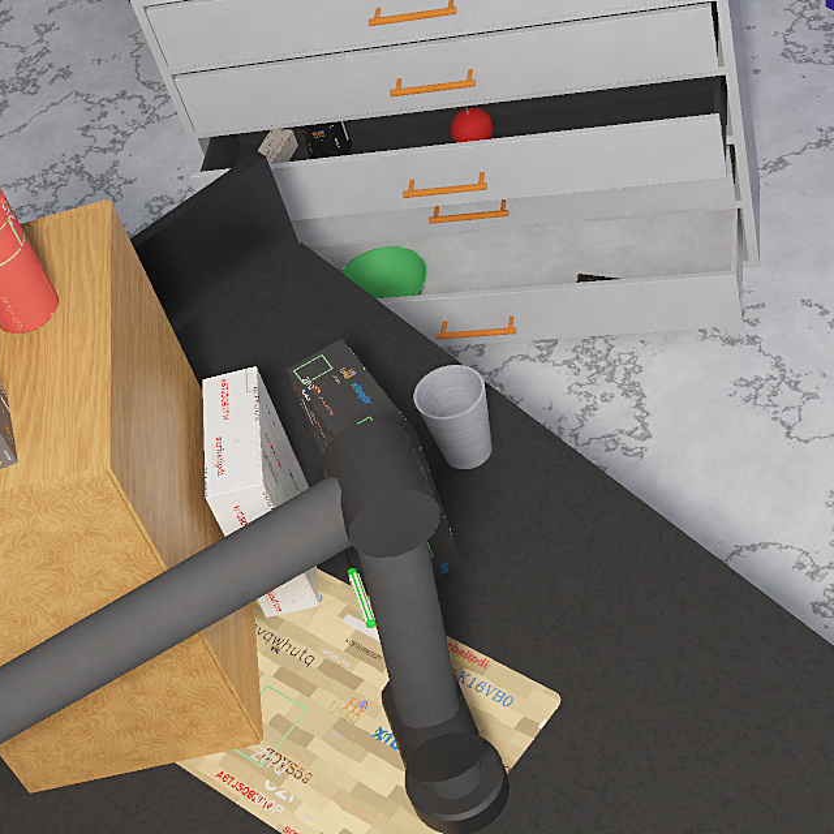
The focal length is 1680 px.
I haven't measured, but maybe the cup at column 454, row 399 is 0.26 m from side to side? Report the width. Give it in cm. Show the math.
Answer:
Distance ~ 176.4 cm
Edge pixels: (430, 430), (486, 402)
Size in the image = sqrt((486 - 430)**2 + (430 - 402)**2) = 63 px
Physical size = distance * size in the image / focal length = 176.4 * 63 / 1680 = 6.6 cm
